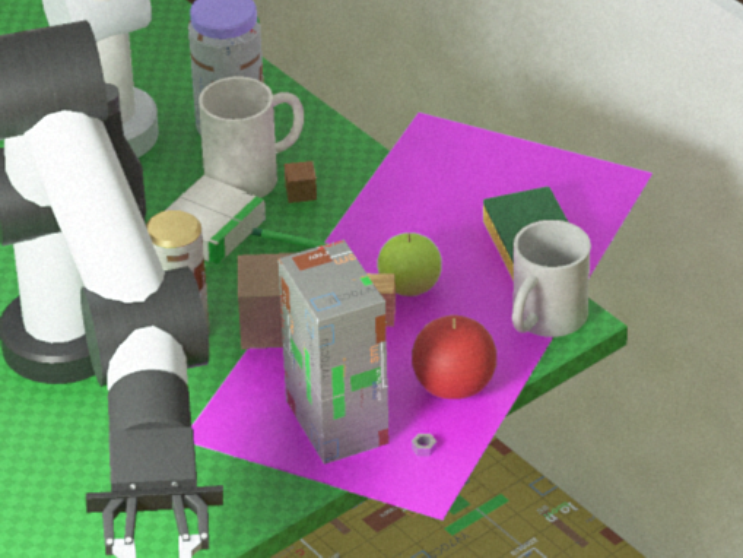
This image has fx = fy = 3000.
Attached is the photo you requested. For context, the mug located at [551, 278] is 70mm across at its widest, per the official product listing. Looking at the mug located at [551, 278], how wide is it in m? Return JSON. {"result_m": 0.07}
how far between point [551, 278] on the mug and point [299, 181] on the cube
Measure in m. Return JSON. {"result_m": 0.32}
